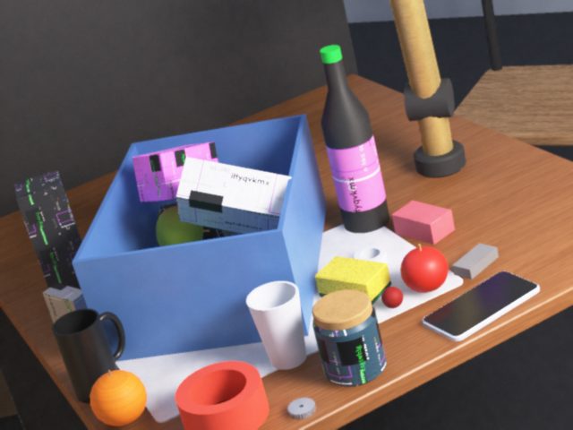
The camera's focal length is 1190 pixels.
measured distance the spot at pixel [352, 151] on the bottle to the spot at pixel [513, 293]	35cm
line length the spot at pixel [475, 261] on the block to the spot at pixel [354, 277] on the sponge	18cm
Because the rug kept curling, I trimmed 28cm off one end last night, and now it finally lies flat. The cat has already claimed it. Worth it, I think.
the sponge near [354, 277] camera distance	171cm
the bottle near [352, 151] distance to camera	183cm
